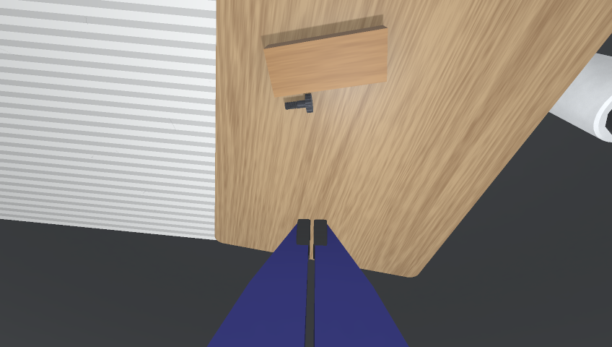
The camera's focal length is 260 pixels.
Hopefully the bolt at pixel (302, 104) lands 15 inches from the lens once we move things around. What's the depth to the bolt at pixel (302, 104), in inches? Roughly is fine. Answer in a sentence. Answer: The depth is 13 inches.
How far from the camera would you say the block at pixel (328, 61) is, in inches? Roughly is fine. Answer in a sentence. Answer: Its depth is about 11 inches.
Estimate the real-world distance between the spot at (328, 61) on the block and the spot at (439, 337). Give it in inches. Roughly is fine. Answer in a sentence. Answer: It comes to 110 inches.
